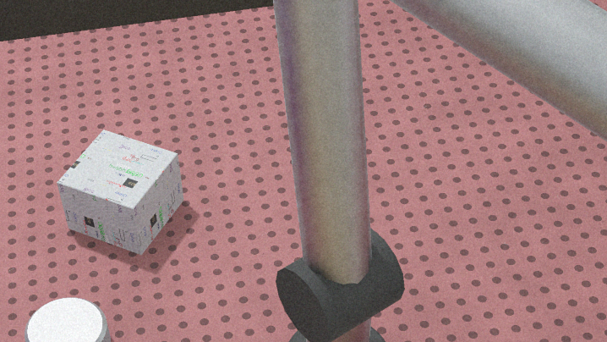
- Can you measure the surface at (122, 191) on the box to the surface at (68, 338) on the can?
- 18 centimetres
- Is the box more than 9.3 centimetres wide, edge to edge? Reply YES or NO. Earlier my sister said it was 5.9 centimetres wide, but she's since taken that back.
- YES
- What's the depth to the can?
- 106.3 centimetres
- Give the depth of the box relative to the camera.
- 113.8 centimetres
